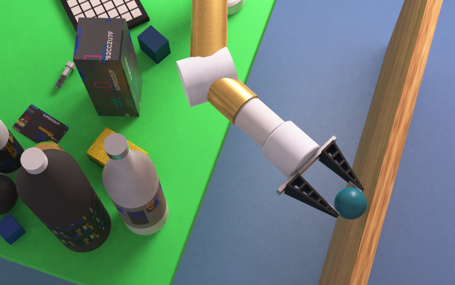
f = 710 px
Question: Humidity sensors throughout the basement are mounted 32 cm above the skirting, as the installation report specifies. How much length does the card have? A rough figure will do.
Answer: 8 cm

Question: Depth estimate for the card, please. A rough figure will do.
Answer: 124 cm

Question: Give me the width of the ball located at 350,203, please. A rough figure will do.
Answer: 4 cm

